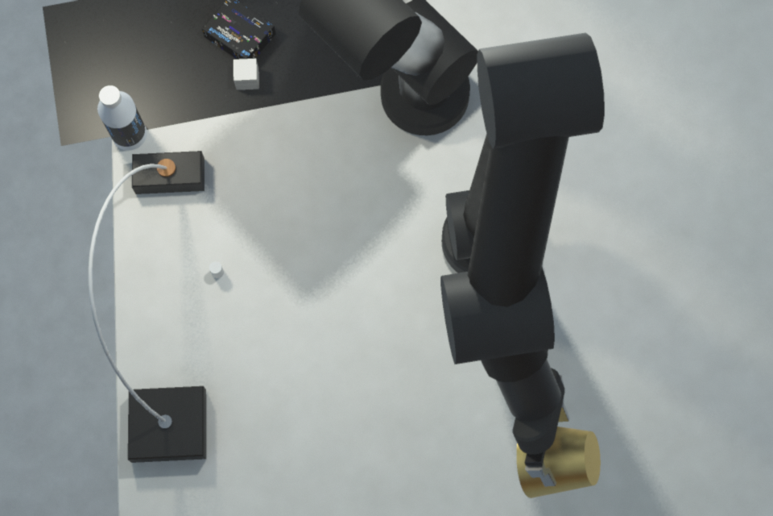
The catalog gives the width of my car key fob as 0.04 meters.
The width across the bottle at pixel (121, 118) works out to 0.05 meters.
